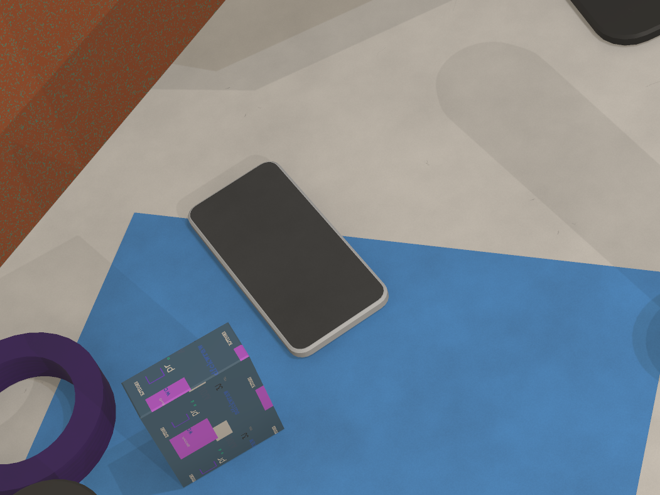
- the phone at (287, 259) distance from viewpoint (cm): 97.7
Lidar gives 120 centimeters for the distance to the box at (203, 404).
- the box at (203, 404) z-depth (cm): 120
